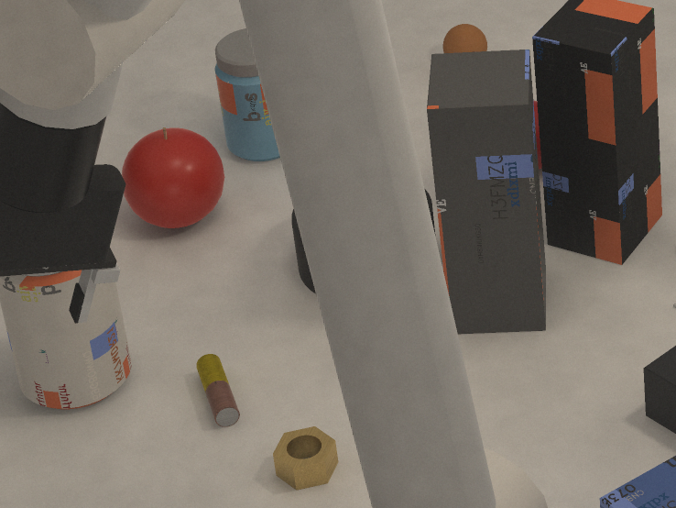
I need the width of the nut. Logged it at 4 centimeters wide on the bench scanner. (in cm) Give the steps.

Physical size ≈ 4.0 cm (from the question)
So the width is 4.0 cm.
